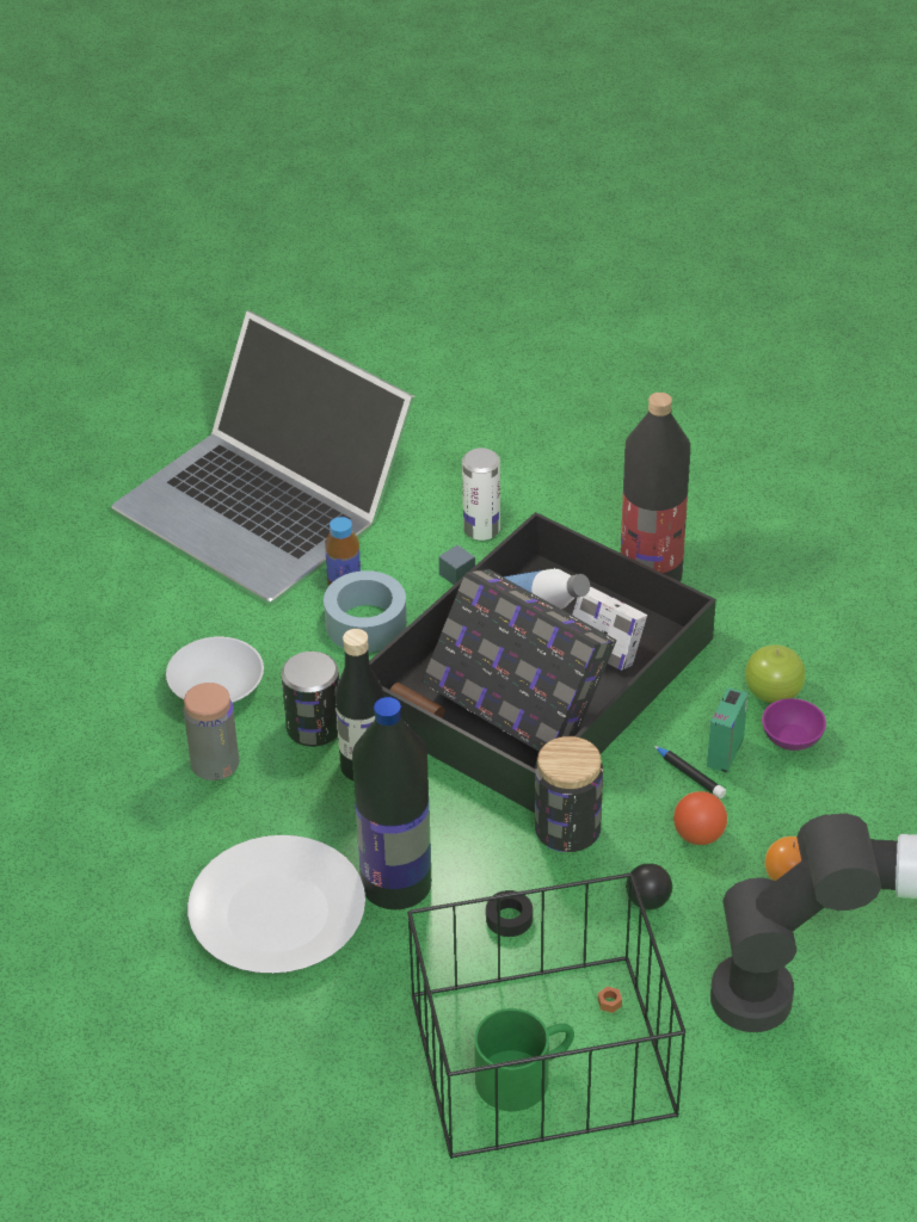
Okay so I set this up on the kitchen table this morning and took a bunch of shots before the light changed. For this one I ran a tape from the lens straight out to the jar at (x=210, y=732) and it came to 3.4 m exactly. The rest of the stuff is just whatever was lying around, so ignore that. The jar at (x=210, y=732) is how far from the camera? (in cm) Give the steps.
Depth: about 340.0 cm (as stated)
So the depth is 340.0 cm.
